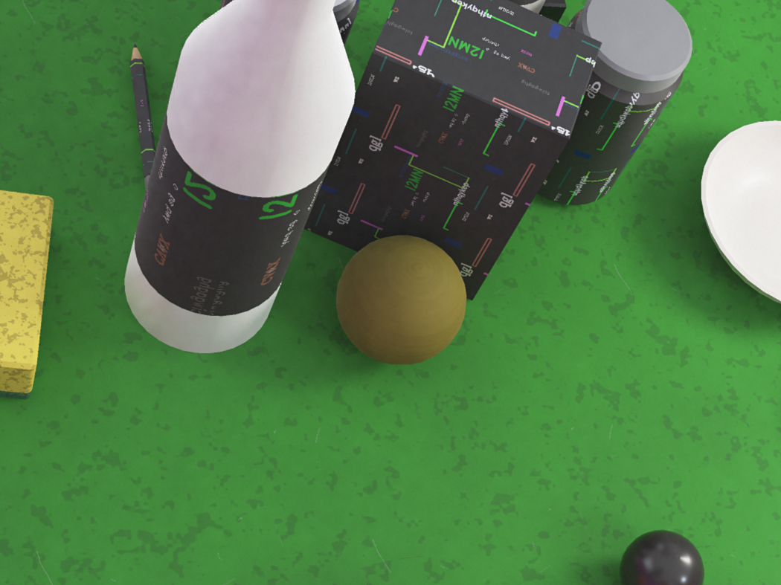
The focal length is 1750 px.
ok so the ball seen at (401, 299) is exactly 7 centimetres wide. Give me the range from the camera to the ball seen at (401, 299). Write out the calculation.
Actual size = 7.0 cm (from the question)
Edge pixels: (336, 299), (465, 299)
Apparent size = 465 - 336 = 129 px
Distance from the camera = focal length · actual size / apparent size = 1750 · 7.0 / 129 = 95.0 cm
